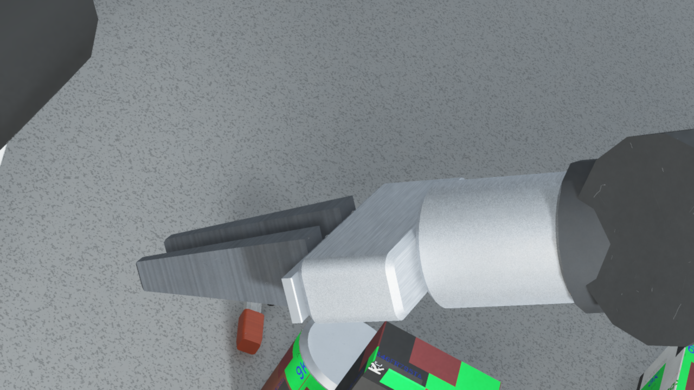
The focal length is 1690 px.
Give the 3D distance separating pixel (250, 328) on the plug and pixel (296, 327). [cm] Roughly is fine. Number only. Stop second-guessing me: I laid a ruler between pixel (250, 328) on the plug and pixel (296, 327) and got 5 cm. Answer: 5
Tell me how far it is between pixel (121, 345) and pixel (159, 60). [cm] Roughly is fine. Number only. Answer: 29
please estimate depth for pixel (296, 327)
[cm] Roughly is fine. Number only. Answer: 116
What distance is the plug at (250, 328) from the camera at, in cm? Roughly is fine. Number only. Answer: 112
